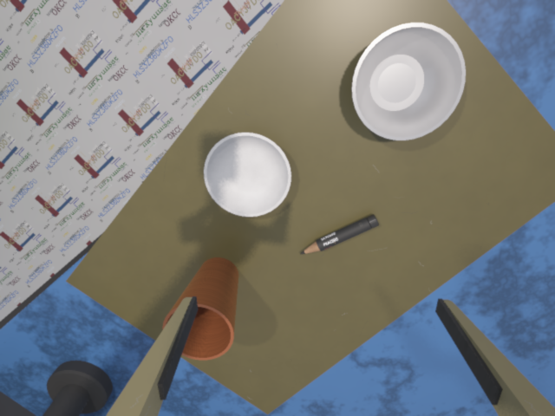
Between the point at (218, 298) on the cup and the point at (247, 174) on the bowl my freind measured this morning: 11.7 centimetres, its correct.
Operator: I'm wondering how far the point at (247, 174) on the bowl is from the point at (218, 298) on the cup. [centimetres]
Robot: 11.7 centimetres.
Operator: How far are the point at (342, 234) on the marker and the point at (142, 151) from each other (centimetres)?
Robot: 99.8 centimetres.
